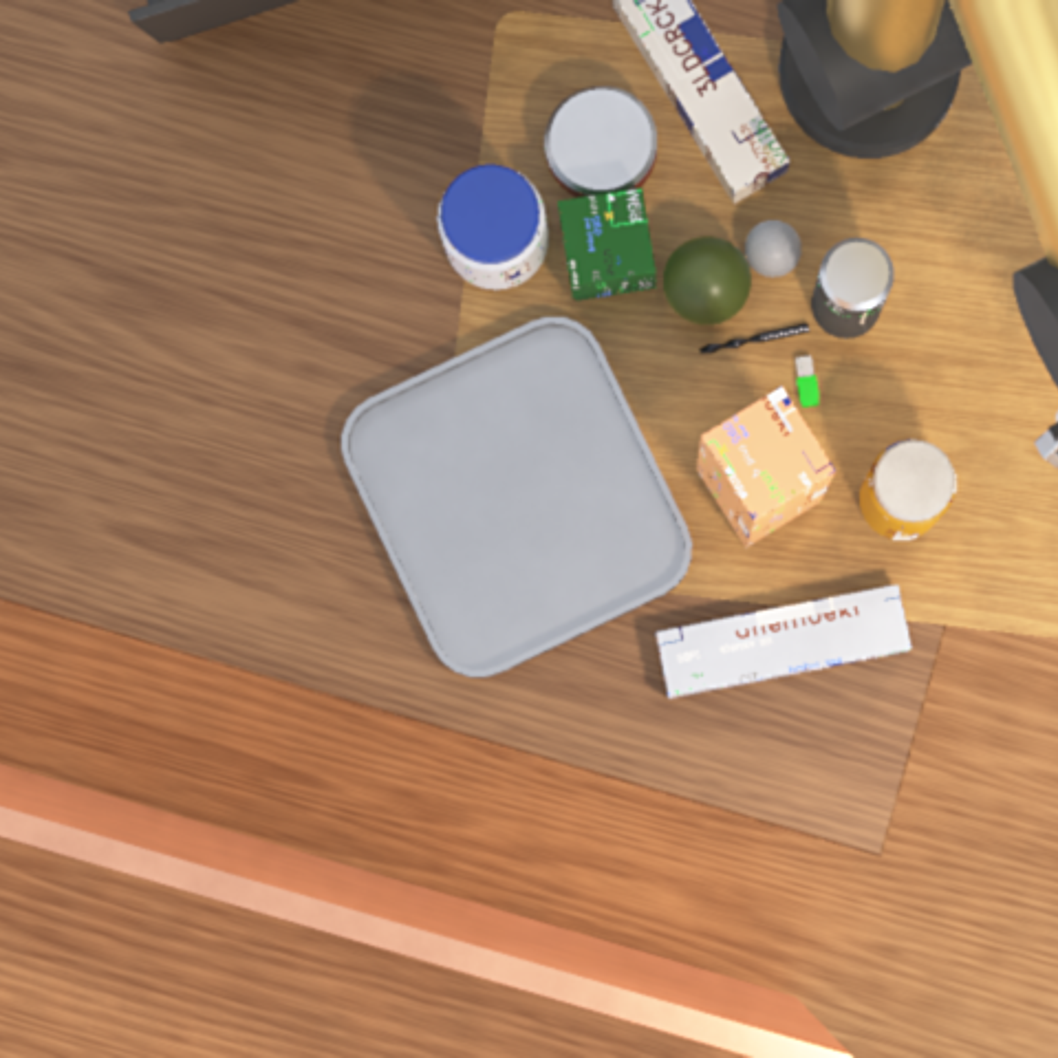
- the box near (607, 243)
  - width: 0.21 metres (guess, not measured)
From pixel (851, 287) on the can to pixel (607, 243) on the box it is 0.19 metres.
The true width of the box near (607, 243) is 0.06 metres.
